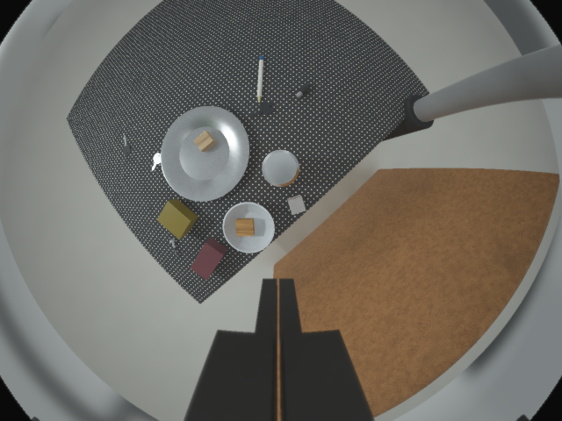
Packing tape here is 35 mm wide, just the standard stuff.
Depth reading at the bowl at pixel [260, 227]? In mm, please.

426 mm

